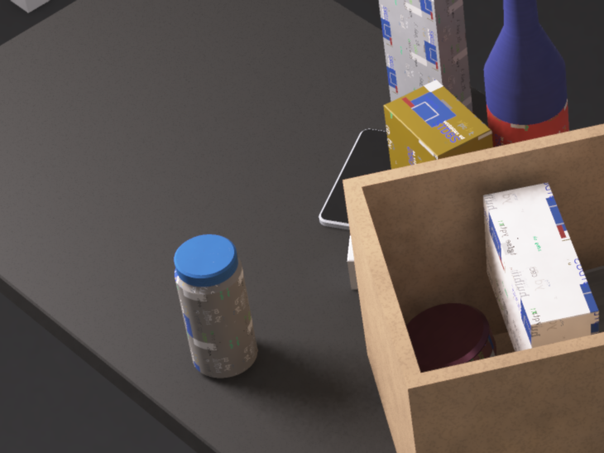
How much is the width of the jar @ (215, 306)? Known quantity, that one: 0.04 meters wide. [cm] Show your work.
Actual span = 4.0 cm (as stated)
There's nothing to calculate: the width is 4.0 cm.
